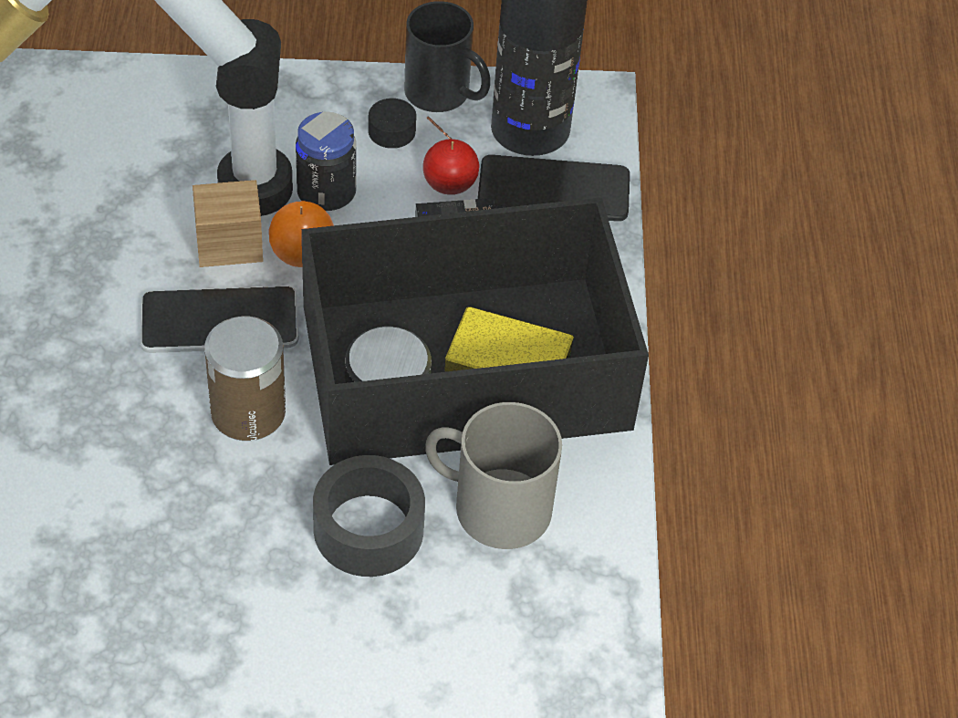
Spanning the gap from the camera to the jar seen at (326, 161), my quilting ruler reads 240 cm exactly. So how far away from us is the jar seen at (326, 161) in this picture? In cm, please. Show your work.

Depth = 240.0 cm (as stated)
Answer: 240.0 cm
